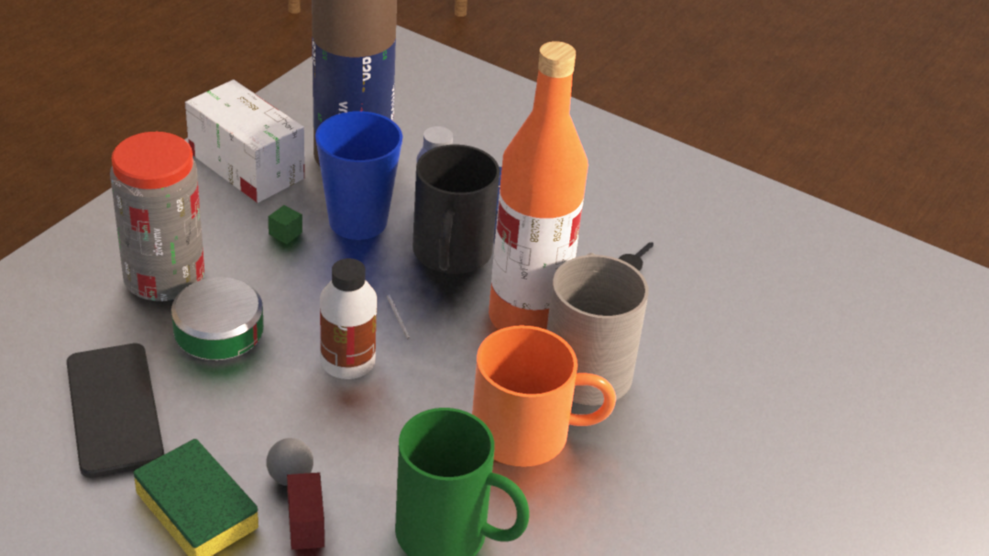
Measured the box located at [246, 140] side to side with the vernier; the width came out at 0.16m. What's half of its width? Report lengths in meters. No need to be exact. Going by the figure you gave, it's 0.08m.
